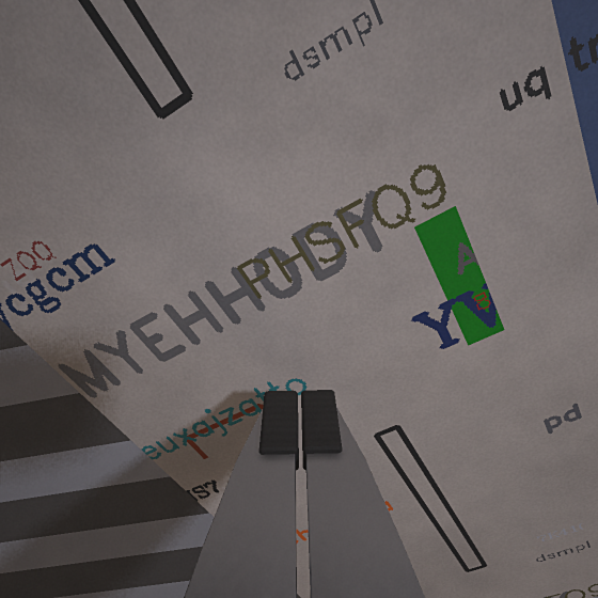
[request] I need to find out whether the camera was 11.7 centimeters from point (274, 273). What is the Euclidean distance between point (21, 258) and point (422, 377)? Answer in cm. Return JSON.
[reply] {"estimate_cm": 10.2}
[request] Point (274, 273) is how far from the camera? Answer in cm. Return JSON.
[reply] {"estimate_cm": 9.4}
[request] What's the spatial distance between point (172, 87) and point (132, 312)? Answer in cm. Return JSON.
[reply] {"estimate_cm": 5.2}
